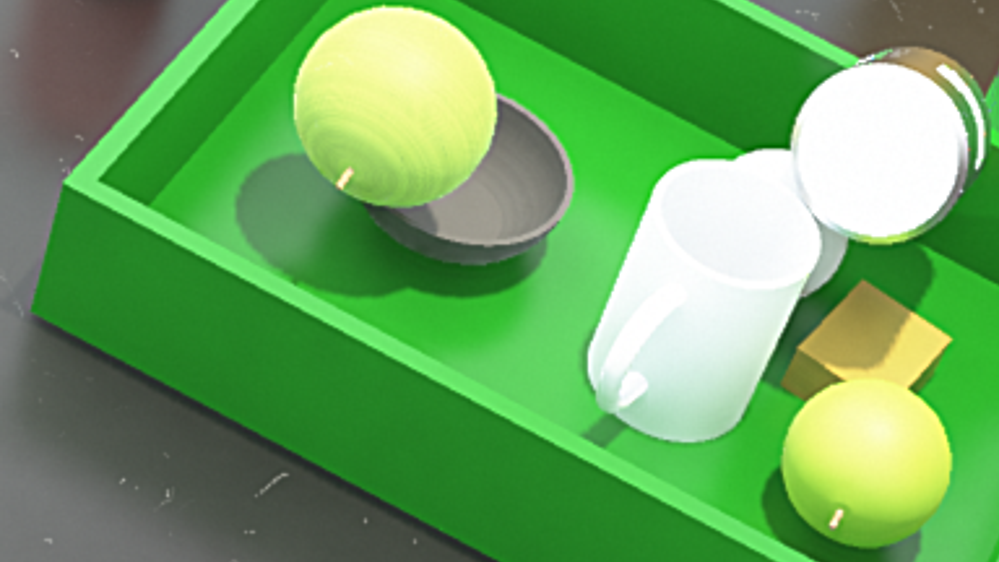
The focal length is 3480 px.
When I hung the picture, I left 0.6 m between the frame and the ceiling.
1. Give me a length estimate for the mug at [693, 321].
Along its longest axis, the mug at [693, 321] measures 0.12 m.
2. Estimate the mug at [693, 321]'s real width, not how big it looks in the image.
The mug at [693, 321] has a width of 0.07 m.
